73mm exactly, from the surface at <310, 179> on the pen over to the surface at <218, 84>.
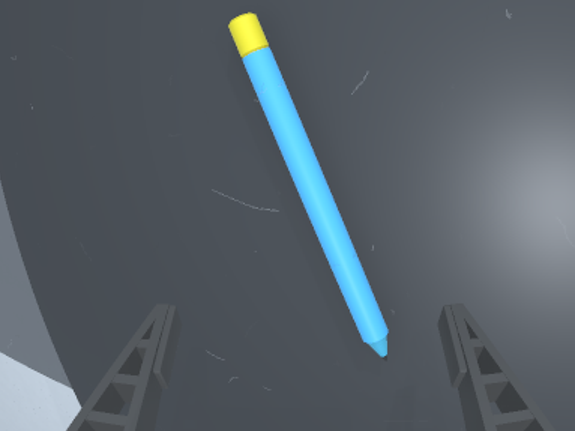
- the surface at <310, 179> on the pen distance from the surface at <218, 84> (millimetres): 73
